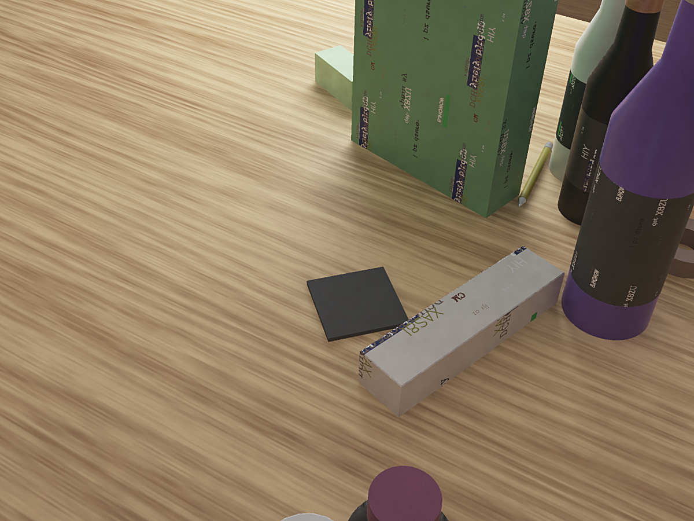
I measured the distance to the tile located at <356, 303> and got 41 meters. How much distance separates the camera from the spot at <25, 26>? About 1.091 meters
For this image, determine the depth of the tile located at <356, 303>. 41 meters can't be right. It looks like about 0.721 meters.
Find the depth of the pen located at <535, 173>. About 0.86 meters
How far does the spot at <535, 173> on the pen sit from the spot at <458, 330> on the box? About 0.272 meters
